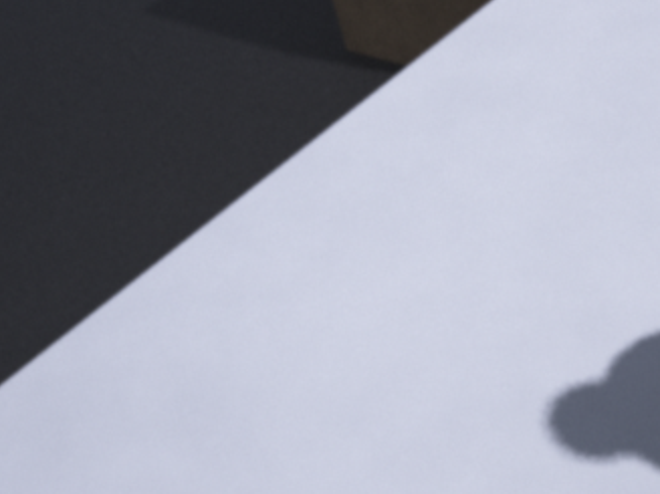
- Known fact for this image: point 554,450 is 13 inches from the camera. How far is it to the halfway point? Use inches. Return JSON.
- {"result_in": 6.5}
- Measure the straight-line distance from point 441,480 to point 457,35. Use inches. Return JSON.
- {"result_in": 14.2}
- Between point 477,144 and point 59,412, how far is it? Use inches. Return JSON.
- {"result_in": 11.1}
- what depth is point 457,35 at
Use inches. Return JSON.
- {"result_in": 23.3}
